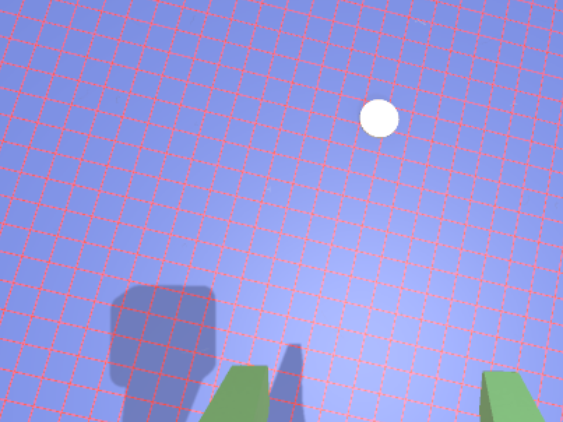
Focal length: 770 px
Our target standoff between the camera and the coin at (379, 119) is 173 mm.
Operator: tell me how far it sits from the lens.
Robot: Close to 363 mm.
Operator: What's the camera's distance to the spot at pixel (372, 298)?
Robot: It's roughly 351 mm from the lens.
